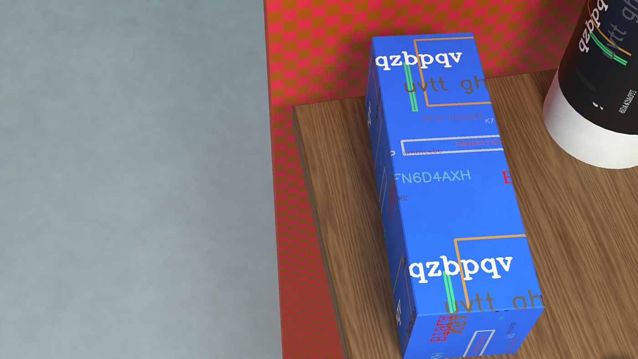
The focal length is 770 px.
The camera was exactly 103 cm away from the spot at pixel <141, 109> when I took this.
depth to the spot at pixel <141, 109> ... 103 cm
